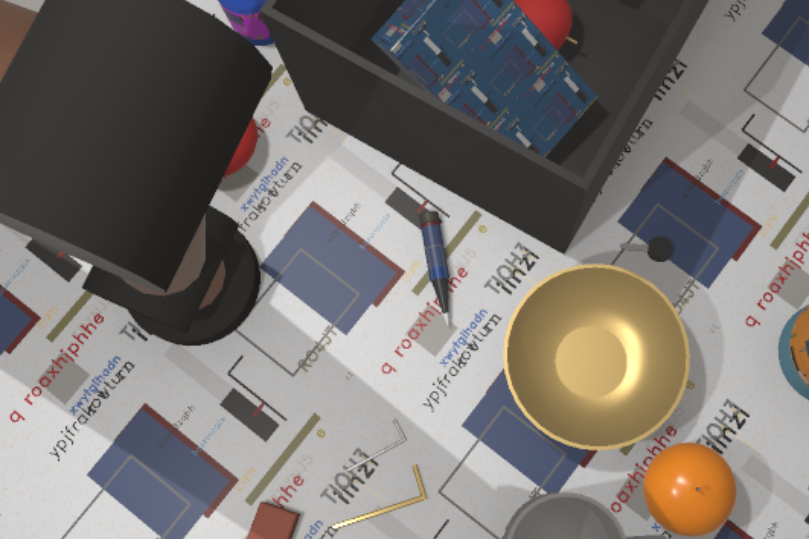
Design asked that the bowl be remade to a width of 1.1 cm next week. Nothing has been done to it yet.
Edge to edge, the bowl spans 14.8 cm.
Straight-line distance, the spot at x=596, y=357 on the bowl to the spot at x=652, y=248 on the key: 10.5 cm.
